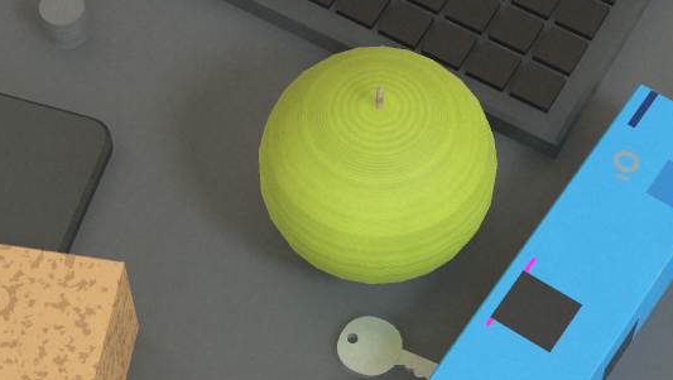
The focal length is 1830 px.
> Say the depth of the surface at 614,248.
63.1cm
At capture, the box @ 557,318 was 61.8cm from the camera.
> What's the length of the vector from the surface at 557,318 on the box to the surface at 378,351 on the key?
6.9cm
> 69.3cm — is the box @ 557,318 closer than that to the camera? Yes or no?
yes
